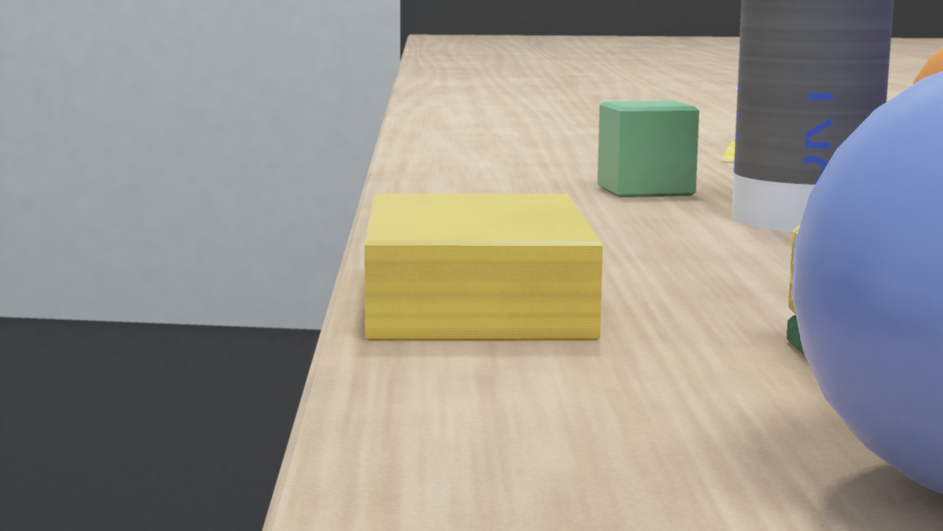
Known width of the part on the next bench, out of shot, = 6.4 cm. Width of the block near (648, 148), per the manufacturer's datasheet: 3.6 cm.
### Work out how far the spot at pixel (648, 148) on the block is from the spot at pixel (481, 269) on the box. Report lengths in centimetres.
20.8

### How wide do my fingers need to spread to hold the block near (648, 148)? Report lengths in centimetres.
3.6

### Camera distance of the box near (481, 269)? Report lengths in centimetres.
29.5

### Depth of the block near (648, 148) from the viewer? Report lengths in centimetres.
49

